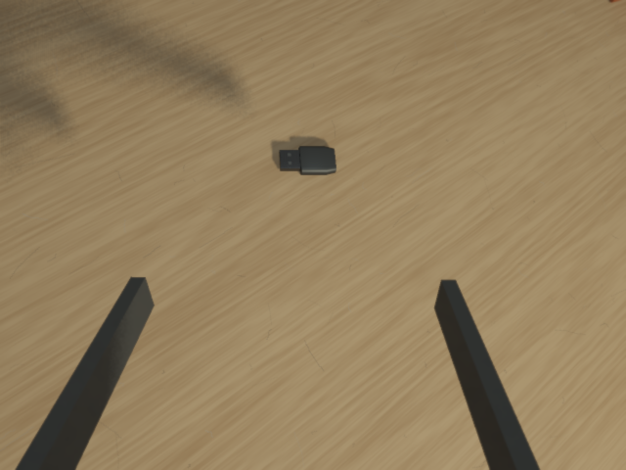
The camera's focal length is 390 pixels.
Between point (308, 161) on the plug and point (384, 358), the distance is 120 mm.
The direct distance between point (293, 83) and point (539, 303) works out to 205 mm.
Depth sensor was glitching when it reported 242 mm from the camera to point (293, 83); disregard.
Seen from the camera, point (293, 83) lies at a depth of 249 mm.
